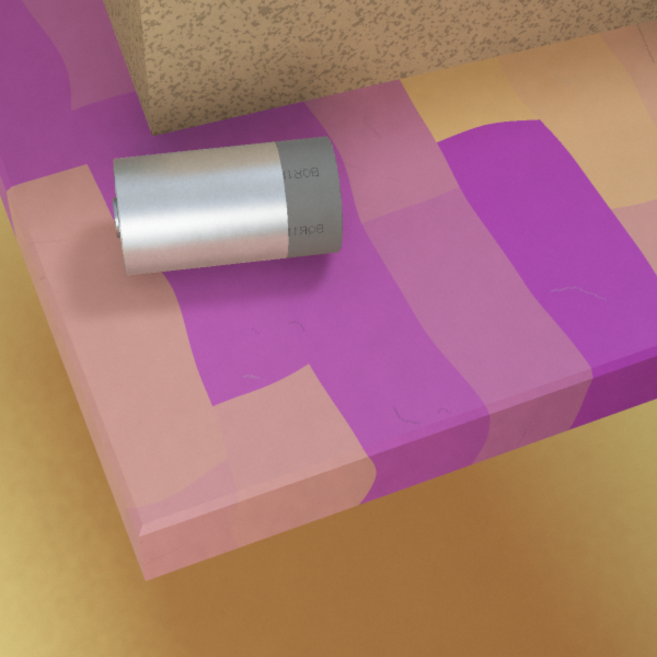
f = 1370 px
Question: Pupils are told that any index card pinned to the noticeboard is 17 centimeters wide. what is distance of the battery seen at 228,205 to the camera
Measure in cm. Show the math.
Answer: True size ≈ 6.2 cm
Endpoints: (114, 217), (339, 193)
Size in the image = √((339 - 114)² + (217 - 193)²) = 226 px
Distance = focal length · true size / size in the image = 1370 · 6.2 / 226 = 37.6 cm
